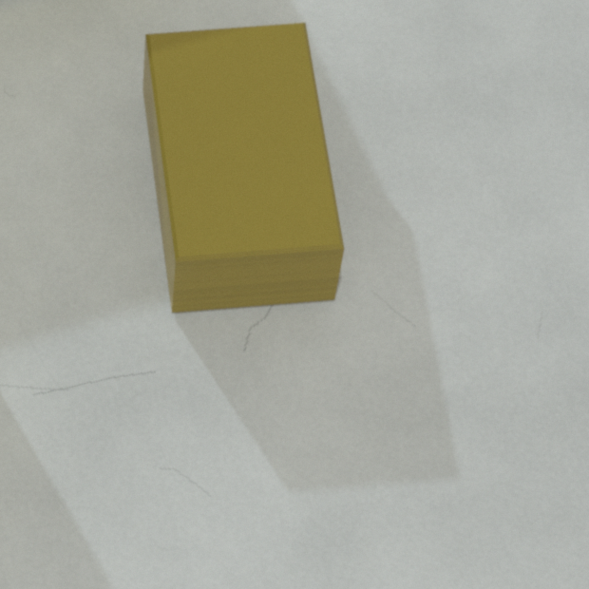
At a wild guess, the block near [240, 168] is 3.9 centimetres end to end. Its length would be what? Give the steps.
Depth ~ 46.1 cm
Edge pixels: (225, 28), (261, 304)
Size in pixels = sqrt((261 - 225)**2 + (304 - 28)**2) = 278 px
Focal length ~ 2580 px
Real size = depth * size in pixels / focal length = 46.1 * 278 / 2580 = 5.0 cm
